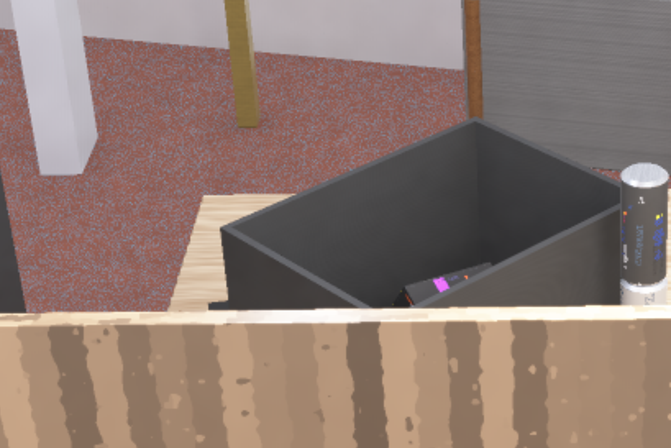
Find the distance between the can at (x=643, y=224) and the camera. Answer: approximately 2.15m
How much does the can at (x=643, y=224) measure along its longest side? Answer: approximately 0.14m
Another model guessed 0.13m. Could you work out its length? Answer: approximately 0.14m
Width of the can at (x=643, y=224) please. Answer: approximately 0.05m
